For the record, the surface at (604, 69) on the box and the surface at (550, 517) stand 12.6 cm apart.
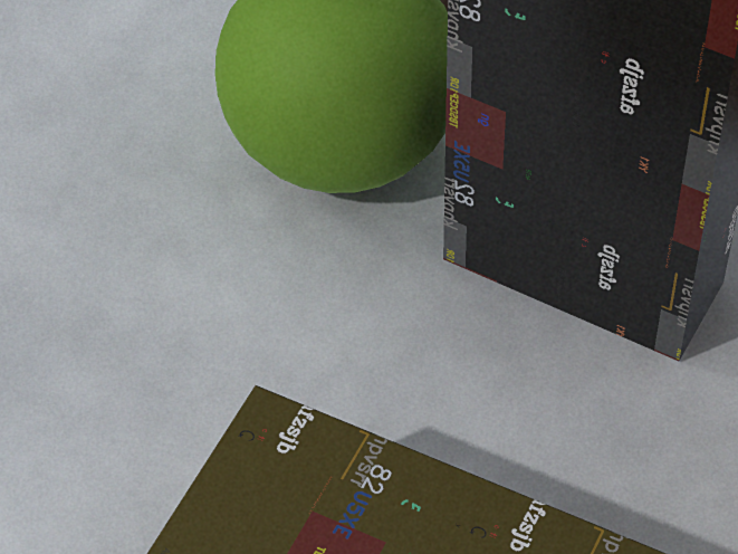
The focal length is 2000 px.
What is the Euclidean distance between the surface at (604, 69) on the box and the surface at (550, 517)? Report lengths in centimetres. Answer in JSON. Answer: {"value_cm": 12.6}
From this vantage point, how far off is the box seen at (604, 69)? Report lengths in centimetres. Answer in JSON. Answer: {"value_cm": 56}
